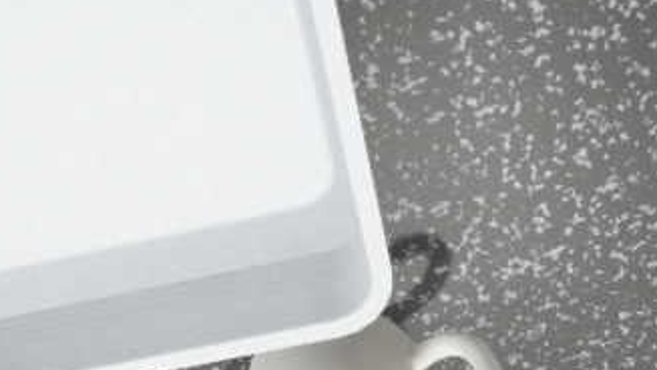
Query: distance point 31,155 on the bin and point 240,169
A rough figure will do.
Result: 9 centimetres
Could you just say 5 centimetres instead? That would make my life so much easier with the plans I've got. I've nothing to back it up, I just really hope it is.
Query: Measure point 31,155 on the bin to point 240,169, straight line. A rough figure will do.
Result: 9 centimetres
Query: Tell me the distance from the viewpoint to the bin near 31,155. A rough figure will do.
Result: 31 centimetres
